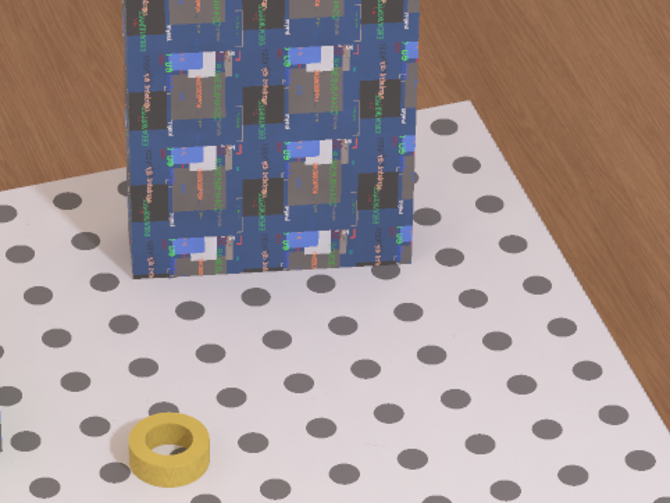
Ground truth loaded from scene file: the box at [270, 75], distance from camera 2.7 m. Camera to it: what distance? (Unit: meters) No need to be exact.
2.7

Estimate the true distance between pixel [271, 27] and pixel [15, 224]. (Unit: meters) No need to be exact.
0.3

